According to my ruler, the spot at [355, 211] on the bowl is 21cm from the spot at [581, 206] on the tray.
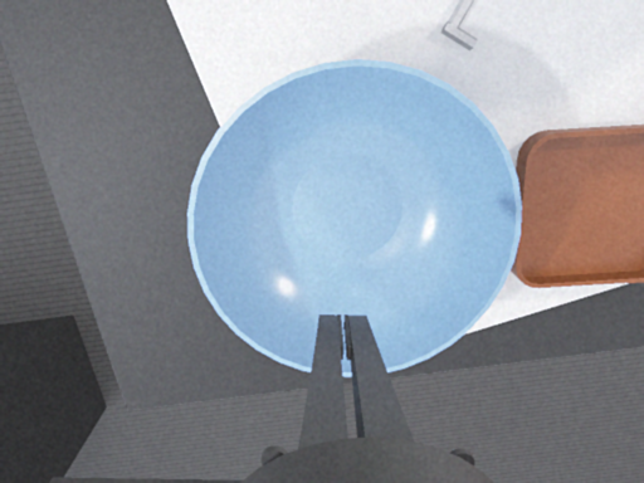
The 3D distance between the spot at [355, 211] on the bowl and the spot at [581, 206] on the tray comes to 21cm.
